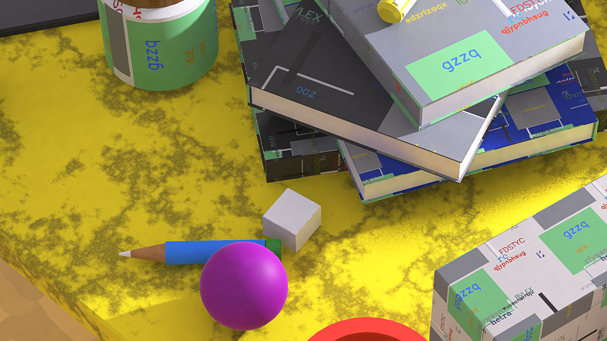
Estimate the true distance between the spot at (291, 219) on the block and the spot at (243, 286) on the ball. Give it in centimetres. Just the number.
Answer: 8.5
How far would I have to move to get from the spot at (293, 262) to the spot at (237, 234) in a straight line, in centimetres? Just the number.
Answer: 4.4
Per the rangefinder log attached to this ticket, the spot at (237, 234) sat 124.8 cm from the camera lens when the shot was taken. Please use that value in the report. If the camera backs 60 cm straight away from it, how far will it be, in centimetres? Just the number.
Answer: 184.8
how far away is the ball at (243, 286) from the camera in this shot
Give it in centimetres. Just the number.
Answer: 116
